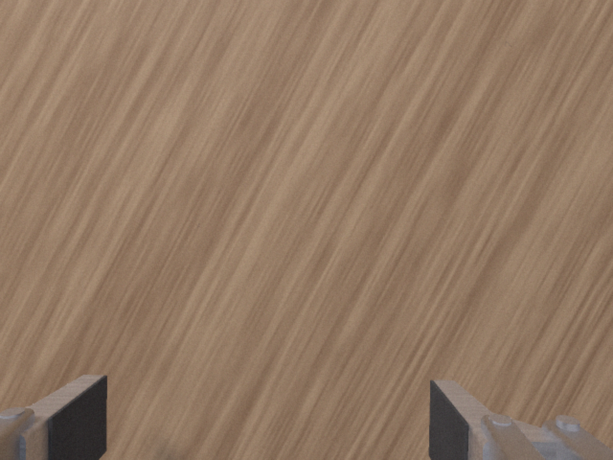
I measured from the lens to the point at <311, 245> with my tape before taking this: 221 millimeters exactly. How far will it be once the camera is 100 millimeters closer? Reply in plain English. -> That comes to 121 millimeters.
